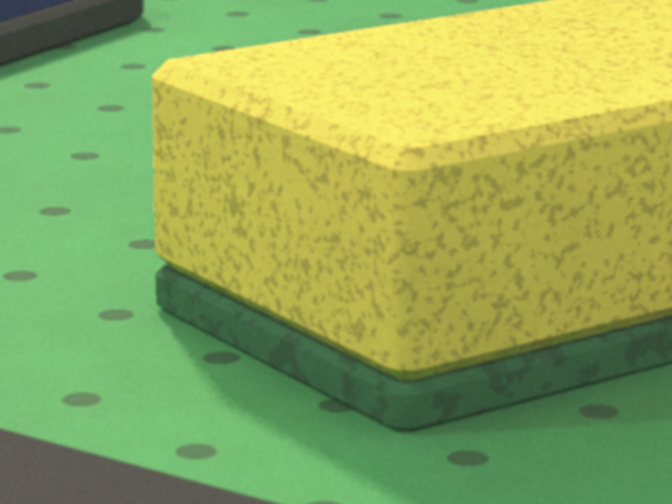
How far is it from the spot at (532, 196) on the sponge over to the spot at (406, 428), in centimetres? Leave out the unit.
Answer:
3
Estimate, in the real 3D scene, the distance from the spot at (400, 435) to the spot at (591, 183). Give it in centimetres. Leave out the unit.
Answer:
3.7
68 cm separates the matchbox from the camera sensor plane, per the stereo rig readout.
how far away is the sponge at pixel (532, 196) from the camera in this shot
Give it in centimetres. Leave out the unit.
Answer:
29.1
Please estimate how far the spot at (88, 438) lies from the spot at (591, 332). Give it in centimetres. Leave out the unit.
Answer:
6.2
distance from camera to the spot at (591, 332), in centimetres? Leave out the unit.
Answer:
30.4
